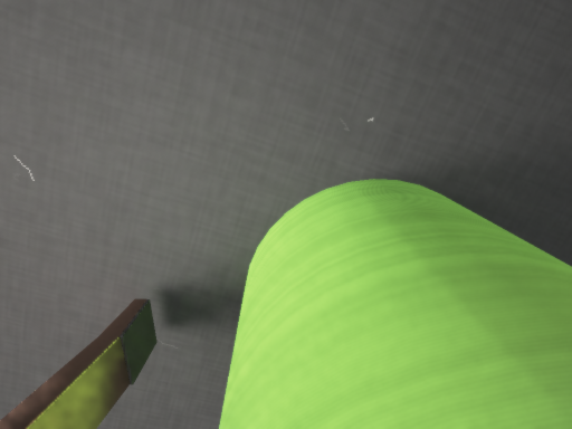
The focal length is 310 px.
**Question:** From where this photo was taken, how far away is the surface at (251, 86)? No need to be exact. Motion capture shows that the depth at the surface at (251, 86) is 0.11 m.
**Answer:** 0.11 m.

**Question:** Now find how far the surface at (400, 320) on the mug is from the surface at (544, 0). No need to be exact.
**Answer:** Around 0.12 m.

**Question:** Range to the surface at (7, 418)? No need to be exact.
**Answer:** Around 0.08 m.

